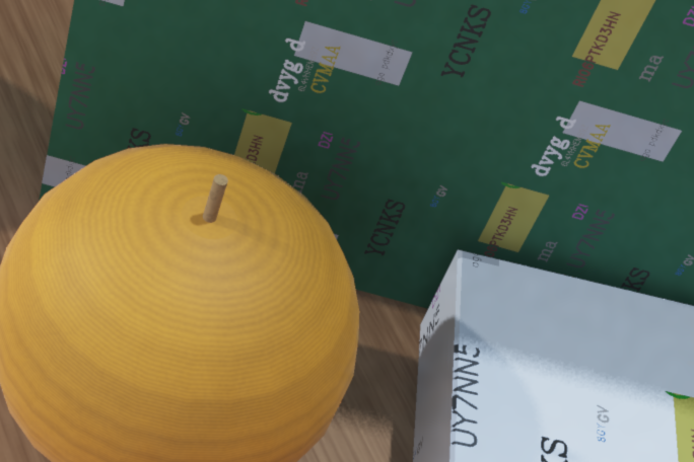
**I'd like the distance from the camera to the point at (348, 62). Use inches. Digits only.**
12.3

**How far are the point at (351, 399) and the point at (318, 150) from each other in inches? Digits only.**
2.2

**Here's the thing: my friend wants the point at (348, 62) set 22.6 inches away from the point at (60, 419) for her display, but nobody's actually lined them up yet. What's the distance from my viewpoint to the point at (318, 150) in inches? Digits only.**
13.1

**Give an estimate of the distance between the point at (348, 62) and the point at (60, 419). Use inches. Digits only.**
3.6

